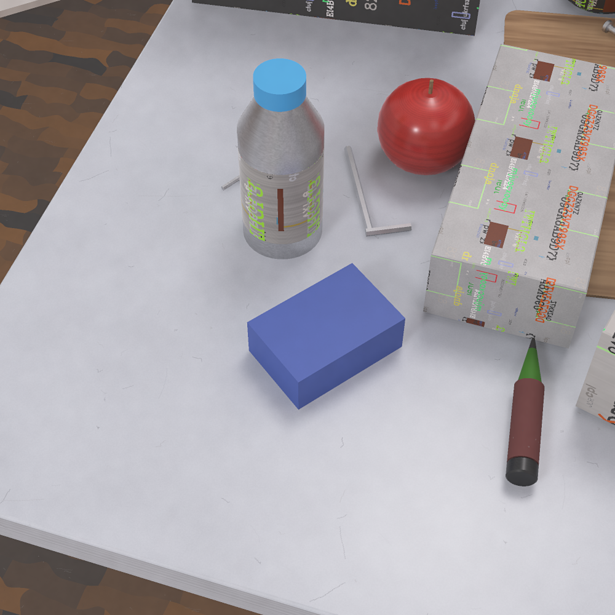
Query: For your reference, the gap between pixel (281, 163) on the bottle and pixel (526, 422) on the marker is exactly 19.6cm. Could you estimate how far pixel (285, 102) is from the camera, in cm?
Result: 61.4cm
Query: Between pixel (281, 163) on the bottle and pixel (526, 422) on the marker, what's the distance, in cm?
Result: 19.6cm
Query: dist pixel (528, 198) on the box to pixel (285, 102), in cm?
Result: 15.4cm
